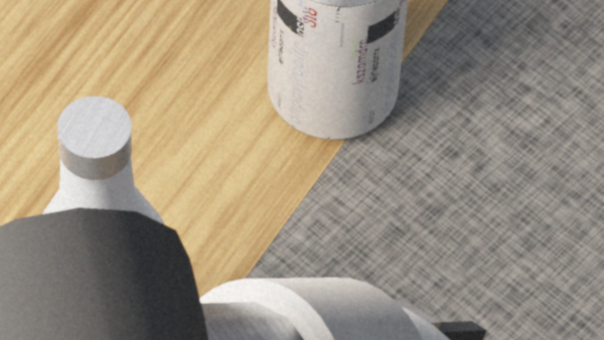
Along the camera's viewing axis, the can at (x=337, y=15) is 1.378 meters out.
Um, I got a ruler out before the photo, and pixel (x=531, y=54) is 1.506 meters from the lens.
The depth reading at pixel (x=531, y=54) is 1.506 meters.
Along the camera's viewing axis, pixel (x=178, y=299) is 0.814 meters out.
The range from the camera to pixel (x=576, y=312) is 1.425 meters.
